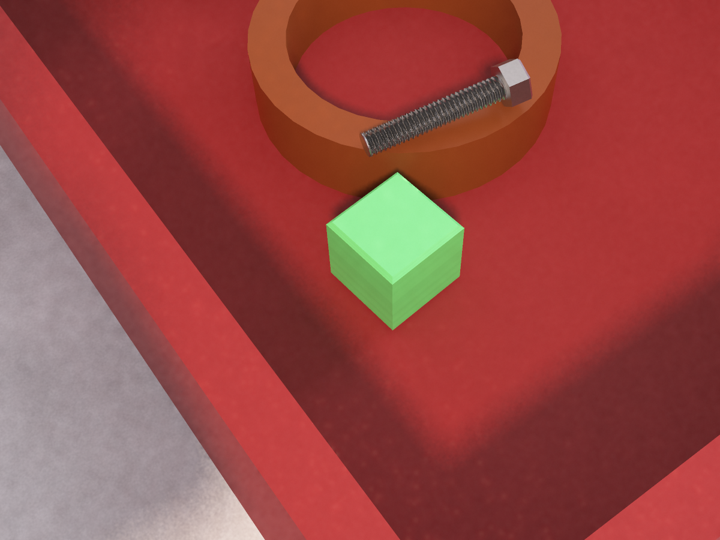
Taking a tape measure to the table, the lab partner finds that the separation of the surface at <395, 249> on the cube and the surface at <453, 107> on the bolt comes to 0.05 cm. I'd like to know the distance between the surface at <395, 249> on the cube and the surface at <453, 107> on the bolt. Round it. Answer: That 0.05 cm doesn't fit this picture. I'd estimate 0.05 metres.
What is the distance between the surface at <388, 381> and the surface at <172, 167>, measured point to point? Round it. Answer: Around 0.1 metres.
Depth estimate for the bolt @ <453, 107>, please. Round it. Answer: Roughly 0.29 metres from the viewpoint.
